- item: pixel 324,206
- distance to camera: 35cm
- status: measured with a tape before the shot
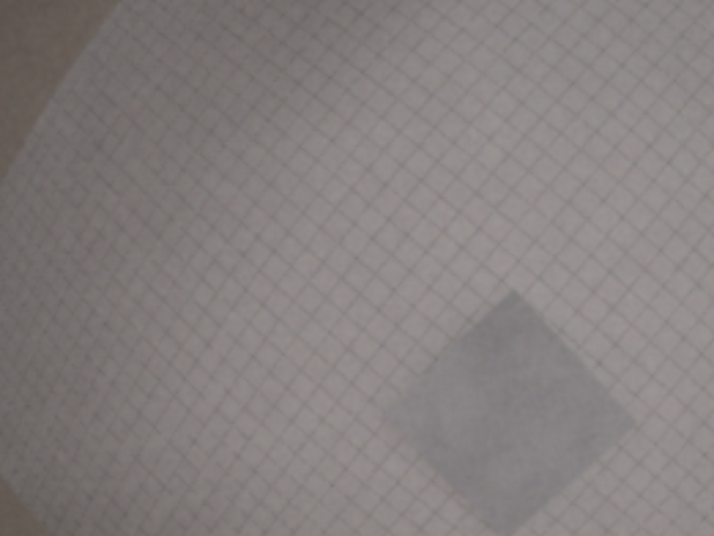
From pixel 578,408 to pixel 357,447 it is 13cm.
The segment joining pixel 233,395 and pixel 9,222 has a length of 23.4cm.
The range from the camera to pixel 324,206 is 35cm.
